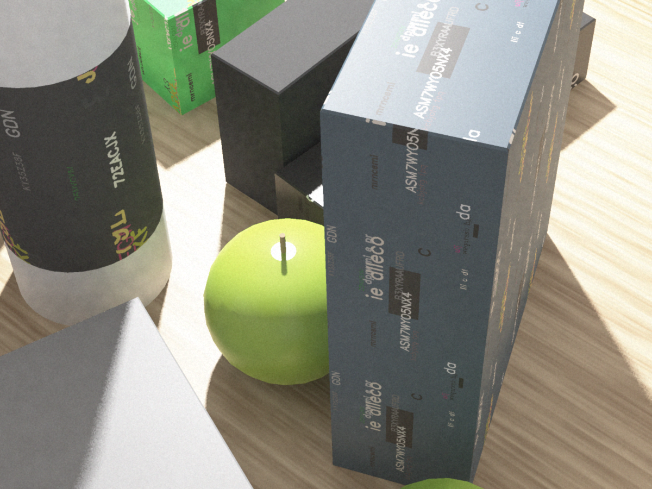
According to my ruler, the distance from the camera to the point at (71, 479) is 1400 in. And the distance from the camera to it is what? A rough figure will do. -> It looks closer to 19 in, so I'd double-check that 1400 in.
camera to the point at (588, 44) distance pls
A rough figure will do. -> ~27 in
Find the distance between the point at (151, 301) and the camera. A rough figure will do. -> ~24 in
